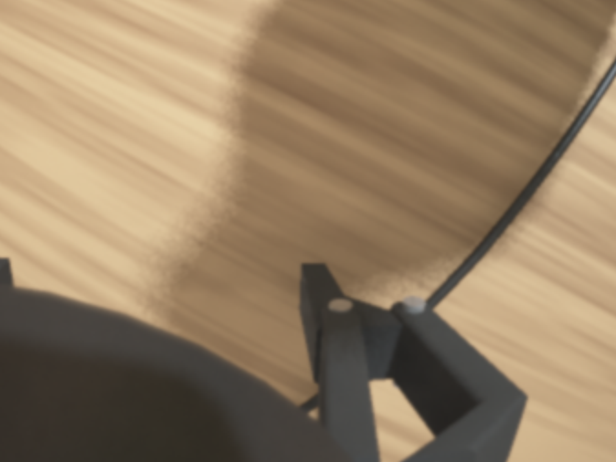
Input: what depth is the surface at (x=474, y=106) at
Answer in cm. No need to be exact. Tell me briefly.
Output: Maybe 14 cm.
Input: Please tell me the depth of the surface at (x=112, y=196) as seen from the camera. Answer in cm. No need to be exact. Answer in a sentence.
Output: It's roughly 14 cm from the lens.
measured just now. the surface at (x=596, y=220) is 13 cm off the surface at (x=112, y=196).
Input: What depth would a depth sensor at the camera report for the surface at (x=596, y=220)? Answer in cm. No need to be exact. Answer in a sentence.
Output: That's 13 cm.
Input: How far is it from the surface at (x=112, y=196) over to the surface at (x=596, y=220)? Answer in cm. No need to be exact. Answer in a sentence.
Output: You said it's 13 cm.
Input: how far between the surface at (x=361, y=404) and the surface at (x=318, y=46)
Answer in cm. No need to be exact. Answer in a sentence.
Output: It comes to 9 cm.
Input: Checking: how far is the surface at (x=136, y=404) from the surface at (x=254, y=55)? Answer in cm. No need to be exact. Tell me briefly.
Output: Straight line: 11 cm.
